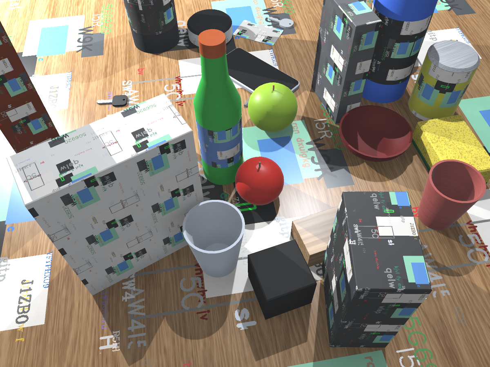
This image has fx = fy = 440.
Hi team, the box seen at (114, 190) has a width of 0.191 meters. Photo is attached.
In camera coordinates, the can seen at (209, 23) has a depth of 0.957 meters.
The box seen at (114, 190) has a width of 0.191 meters.
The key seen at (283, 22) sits 1.015 meters from the camera.
